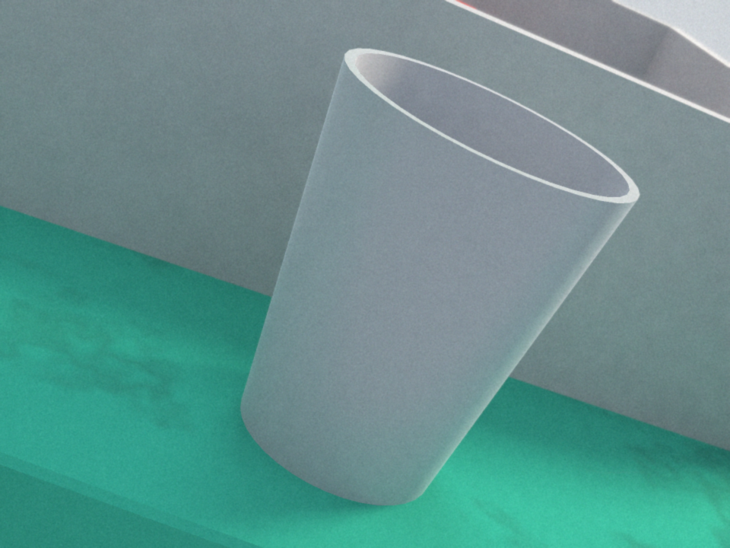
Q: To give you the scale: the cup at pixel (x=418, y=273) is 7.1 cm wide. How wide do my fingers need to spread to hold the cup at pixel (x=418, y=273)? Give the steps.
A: Physical size = 7.1 cm, as given
Answer: 7.1 cm
